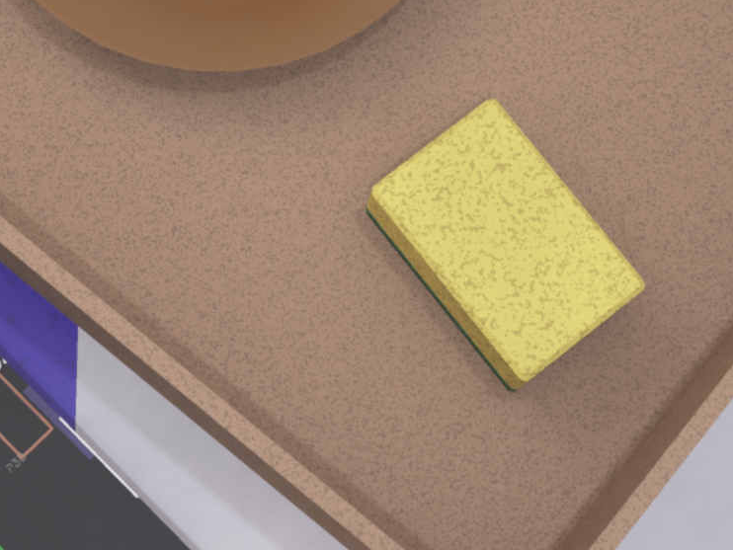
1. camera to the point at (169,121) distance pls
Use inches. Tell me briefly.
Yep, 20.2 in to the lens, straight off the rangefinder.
20.2 in.
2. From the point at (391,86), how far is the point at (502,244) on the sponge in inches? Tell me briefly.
2.5 in
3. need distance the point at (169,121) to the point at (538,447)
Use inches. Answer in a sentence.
It comes to 5.5 in.
